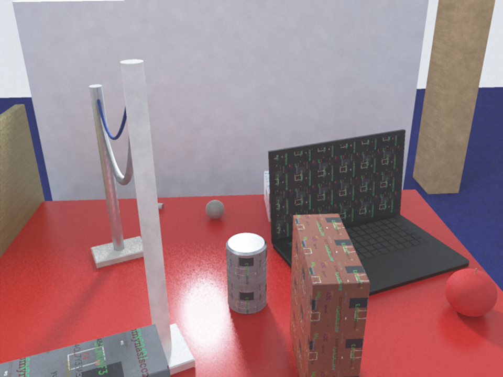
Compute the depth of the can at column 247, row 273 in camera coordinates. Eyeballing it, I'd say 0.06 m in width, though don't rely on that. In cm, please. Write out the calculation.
Actual size ≈ 6.3 cm
Edge pixels: (227, 273), (266, 273)
Size in pixels = 266 − 227 = 39 px
Focal length ≈ 480 px
Distance from the camera = focal length × actual size ÷ size in pixels = 480 × 6.3 ÷ 39 = 77.5 cm
